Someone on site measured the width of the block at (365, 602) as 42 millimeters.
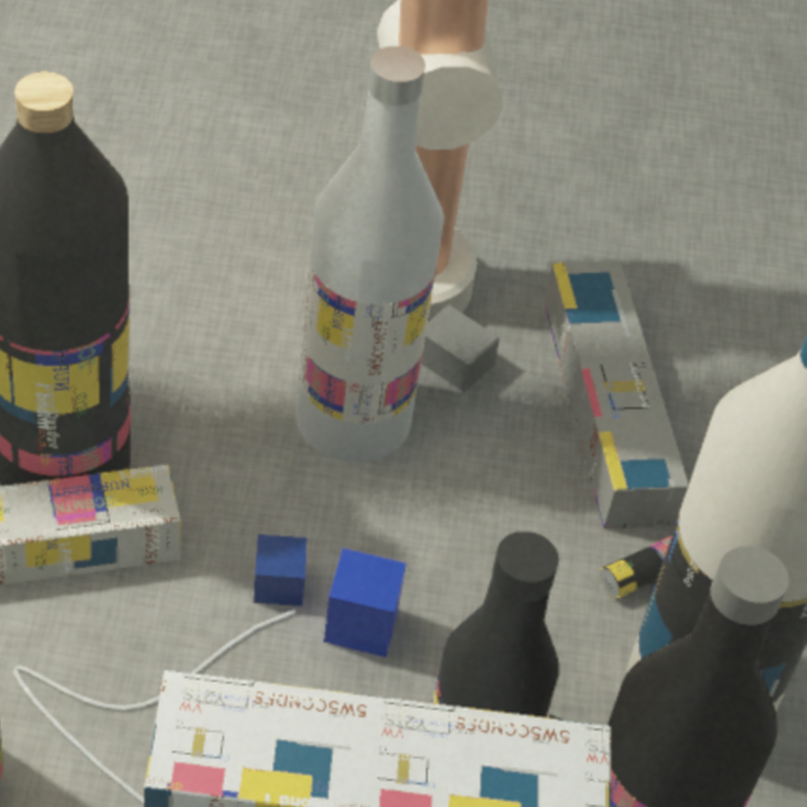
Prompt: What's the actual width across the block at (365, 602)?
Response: 42 millimeters

